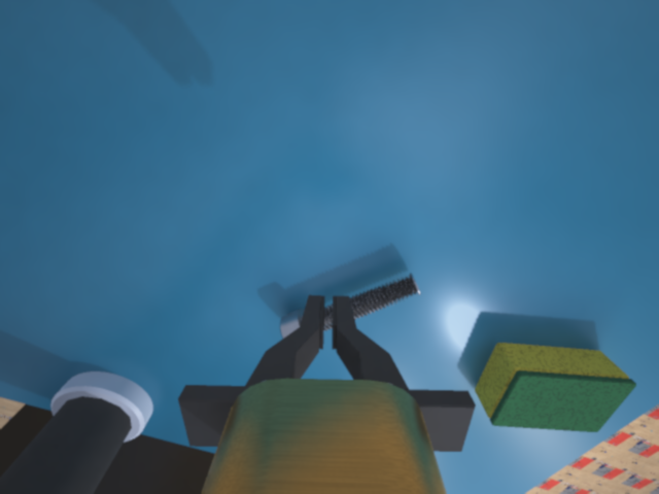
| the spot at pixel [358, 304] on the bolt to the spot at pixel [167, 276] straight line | 16.2 centimeters. |
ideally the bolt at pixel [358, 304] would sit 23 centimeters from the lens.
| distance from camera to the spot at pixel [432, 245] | 23.8 centimeters. |
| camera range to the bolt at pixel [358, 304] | 23.6 centimeters. |
